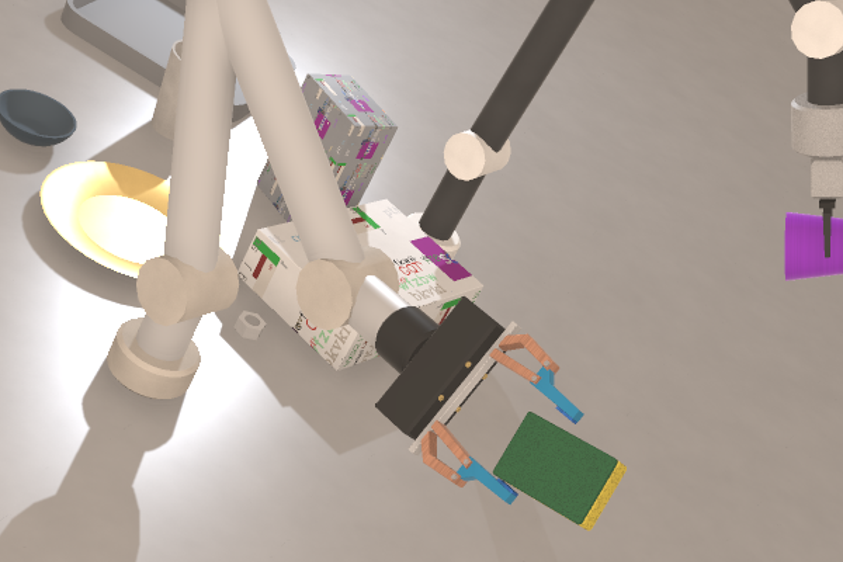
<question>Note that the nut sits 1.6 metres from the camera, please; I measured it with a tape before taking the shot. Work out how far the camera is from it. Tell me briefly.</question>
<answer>Using the given value, 1.6 metres.</answer>
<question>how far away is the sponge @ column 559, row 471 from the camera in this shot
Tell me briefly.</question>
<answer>1.222 metres from the camera.</answer>
